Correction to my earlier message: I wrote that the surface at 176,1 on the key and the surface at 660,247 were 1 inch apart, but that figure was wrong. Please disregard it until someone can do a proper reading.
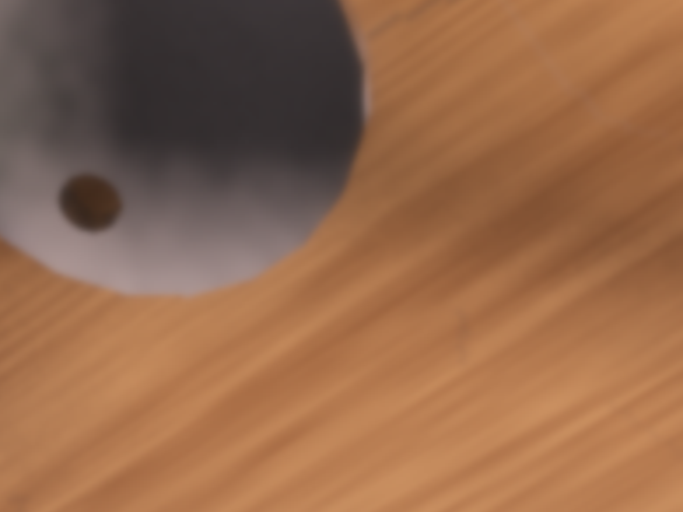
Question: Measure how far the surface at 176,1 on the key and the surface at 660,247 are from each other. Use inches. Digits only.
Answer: 1.3

